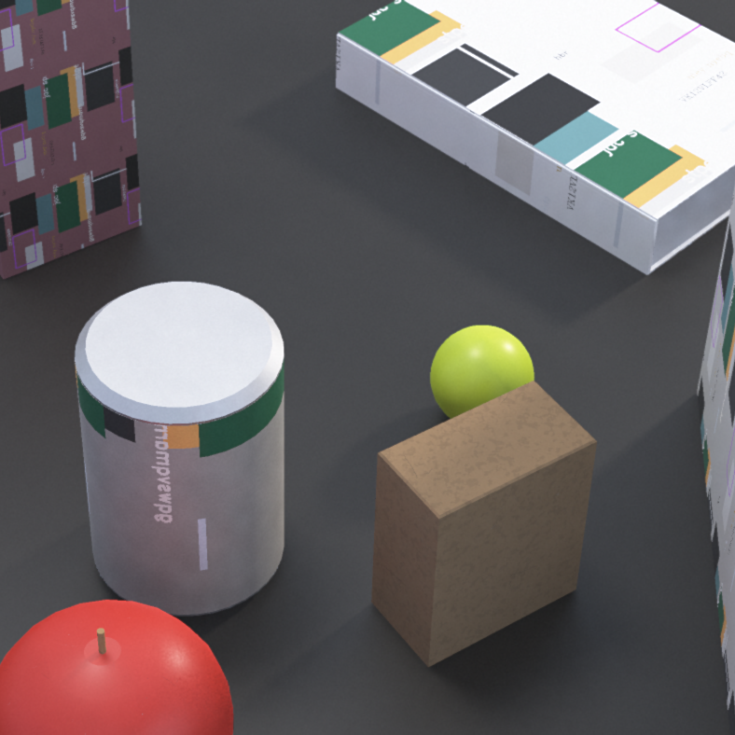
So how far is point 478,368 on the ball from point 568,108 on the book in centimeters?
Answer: 19 centimeters
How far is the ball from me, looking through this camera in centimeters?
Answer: 85 centimeters
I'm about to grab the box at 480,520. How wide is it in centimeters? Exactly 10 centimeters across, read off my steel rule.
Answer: 10 centimeters
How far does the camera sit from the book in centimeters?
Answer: 104 centimeters
